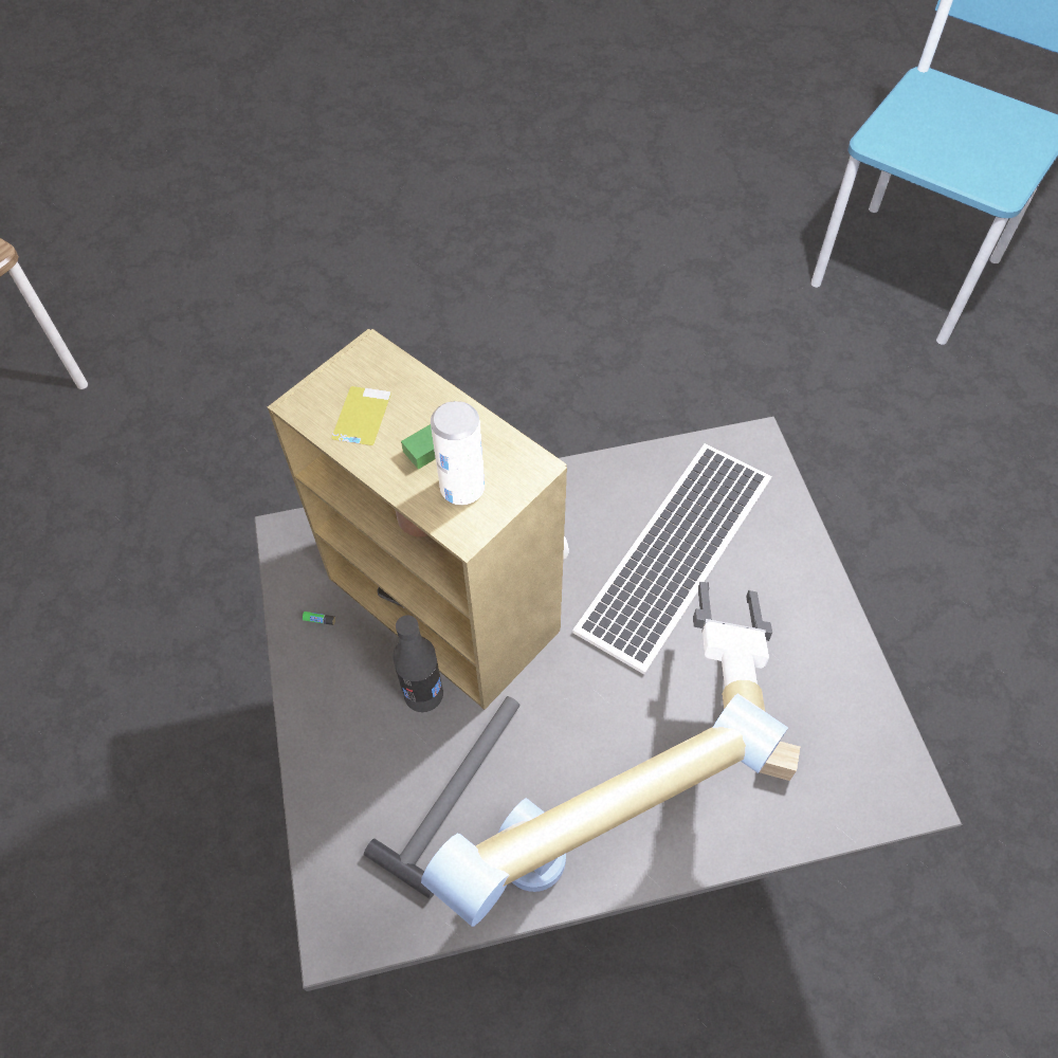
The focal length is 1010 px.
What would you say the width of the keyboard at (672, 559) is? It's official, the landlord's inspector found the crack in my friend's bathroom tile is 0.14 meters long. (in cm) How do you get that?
Distance from the camera ≈ 163.9 cm
Endpoints: (641, 534), (706, 577)
Apparent size = √((706 - 641)² + (577 - 534)²) = 78 px
Real size = distance from the camera · apparent size / focal length = 163.9 · 78 / 1010 = 12.7 cm
